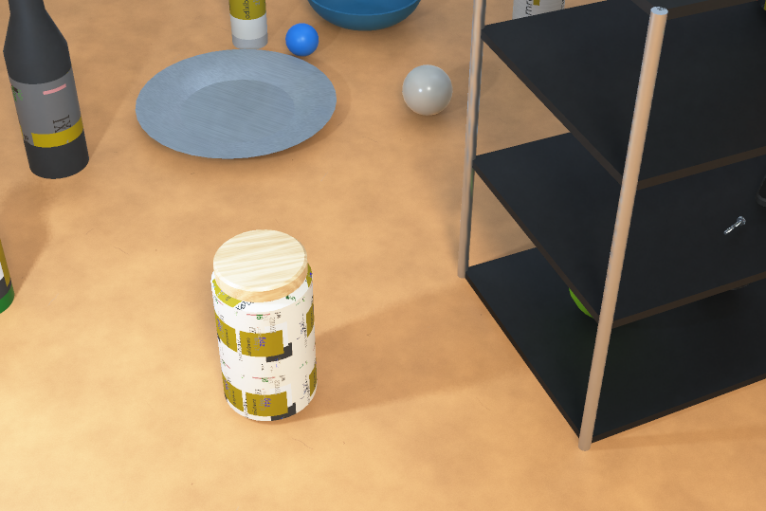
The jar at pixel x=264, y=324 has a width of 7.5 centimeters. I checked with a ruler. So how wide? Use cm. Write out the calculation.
True size = 7.5 cm (given)
So the width is 7.5 cm.
